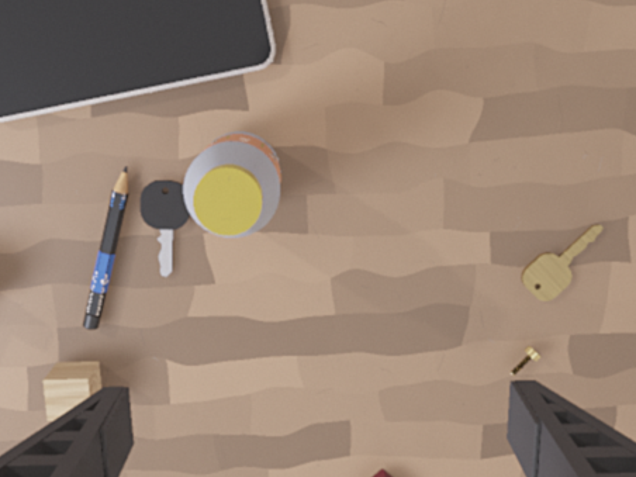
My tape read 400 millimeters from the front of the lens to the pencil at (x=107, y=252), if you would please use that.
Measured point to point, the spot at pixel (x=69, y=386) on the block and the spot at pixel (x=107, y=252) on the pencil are 78 millimeters apart.
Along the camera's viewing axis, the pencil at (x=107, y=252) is 400 millimeters out.
